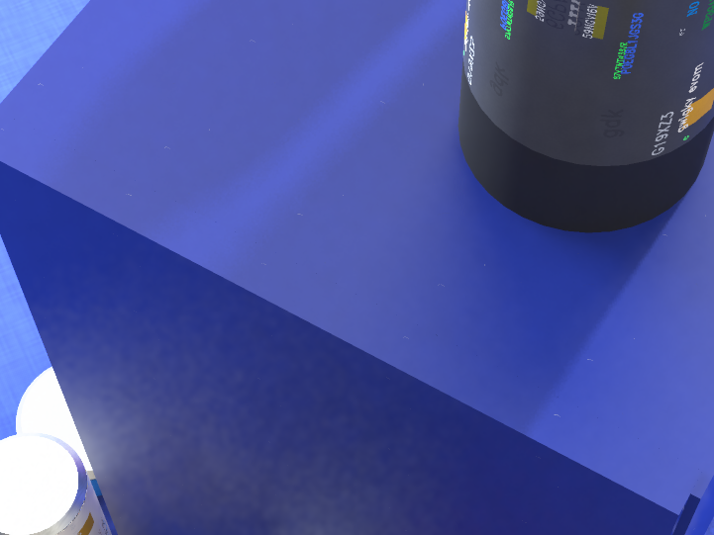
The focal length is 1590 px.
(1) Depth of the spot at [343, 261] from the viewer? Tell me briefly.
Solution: Around 53.8 centimeters.
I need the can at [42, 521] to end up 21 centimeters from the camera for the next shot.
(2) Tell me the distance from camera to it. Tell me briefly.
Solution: Roughly 84.2 centimeters.
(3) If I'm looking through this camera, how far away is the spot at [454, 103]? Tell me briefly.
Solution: Looks like 57.1 centimeters.
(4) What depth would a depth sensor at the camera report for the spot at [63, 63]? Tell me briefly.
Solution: Looks like 58.3 centimeters.
